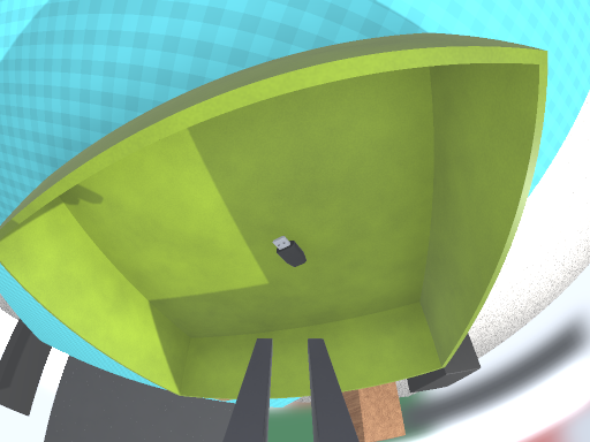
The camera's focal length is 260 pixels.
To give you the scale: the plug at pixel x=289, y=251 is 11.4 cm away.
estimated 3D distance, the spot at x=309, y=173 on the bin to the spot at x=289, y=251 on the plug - 3.7 cm.
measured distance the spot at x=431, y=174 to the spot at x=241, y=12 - 9.1 cm.
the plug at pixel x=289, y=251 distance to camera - 11.4 cm.
